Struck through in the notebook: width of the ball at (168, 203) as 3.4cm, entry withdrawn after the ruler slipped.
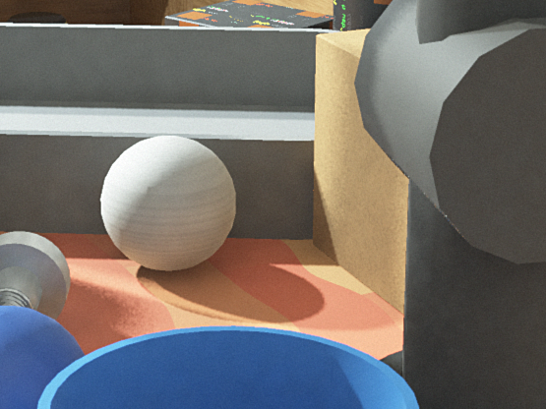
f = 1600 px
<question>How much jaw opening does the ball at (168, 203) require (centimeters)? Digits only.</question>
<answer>5.5</answer>
